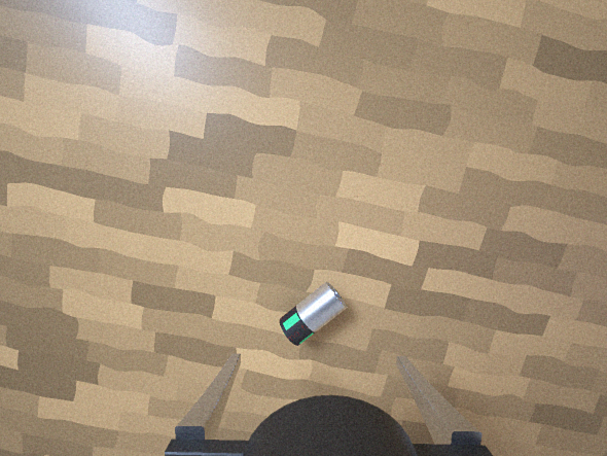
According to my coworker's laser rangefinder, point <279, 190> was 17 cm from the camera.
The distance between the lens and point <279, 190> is 17 cm.
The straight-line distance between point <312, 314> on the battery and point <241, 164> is 11 cm.
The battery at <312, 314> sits 16 cm from the camera.
